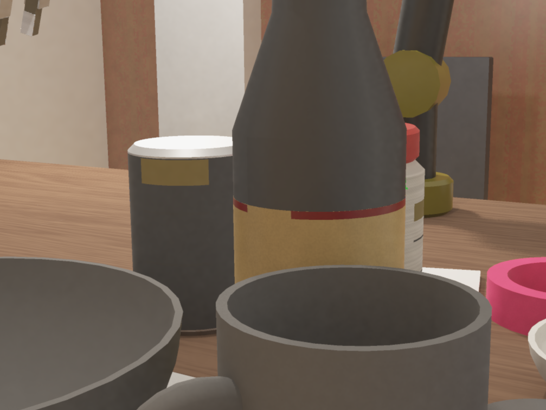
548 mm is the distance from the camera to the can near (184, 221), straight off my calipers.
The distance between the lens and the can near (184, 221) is 548 mm.
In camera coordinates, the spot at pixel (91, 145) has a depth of 4979 mm.
